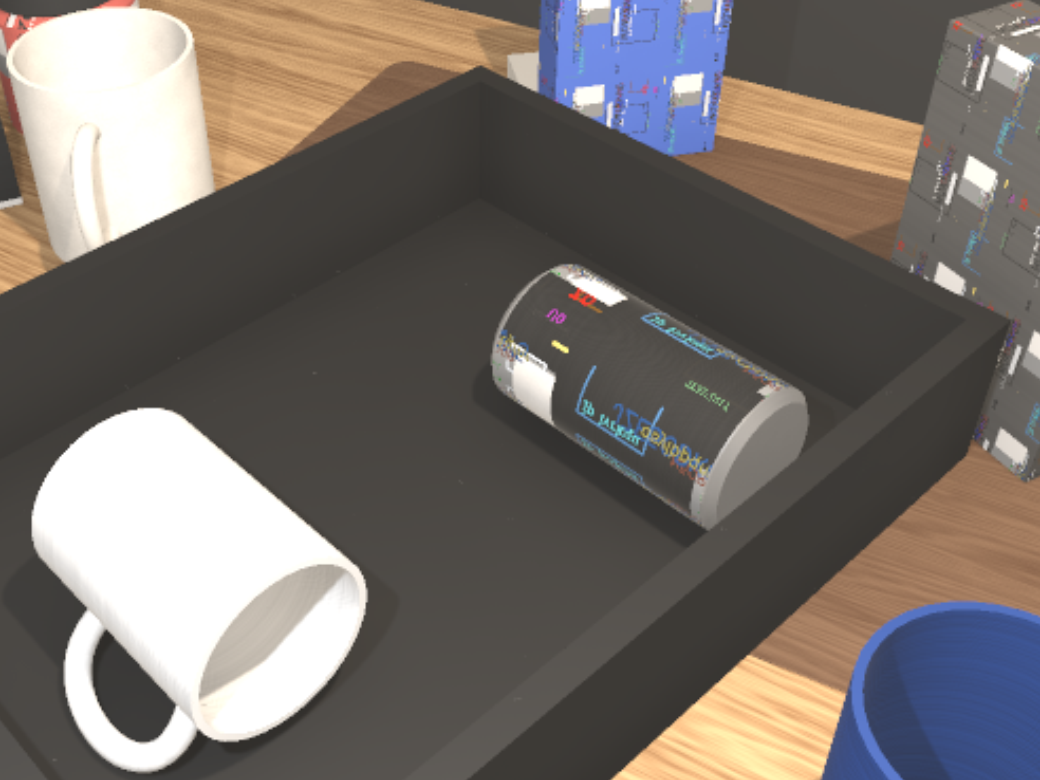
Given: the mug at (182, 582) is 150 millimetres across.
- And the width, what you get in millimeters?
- 150 millimetres, going by the figure you gave.
